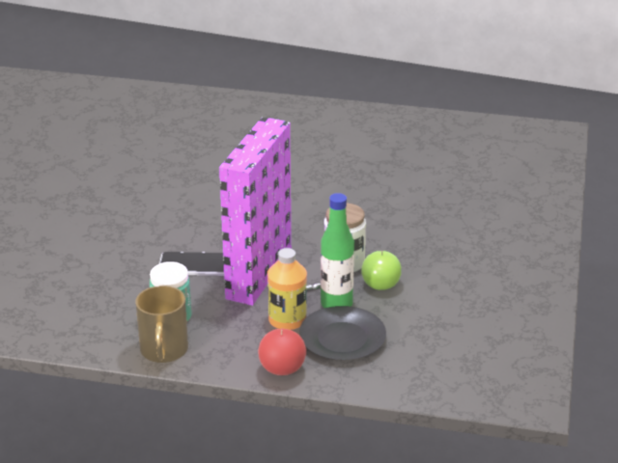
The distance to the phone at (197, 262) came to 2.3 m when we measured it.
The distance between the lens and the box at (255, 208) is 2.1 m.
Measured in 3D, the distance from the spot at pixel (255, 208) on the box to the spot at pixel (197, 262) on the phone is 0.2 m.
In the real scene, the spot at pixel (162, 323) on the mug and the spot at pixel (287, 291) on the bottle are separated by 0.2 m, point to point.
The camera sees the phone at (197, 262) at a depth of 2.3 m.
